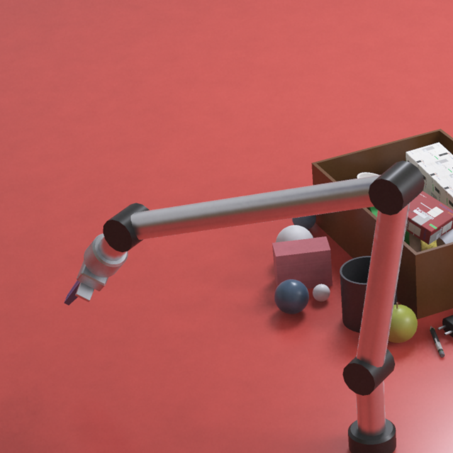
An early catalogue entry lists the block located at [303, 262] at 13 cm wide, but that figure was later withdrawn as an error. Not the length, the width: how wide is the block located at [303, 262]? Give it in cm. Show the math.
Distance from the camera ≈ 296.9 cm
Edges: (274, 267), (330, 261)
Span in pixels = √((330 - 274)² + (267 - 261)²) = 56 px
Focal length ≈ 1790 px
Real span = distance from the camera · span in pixels / focal length = 296.9 · 56 / 1790 = 9.3 cm
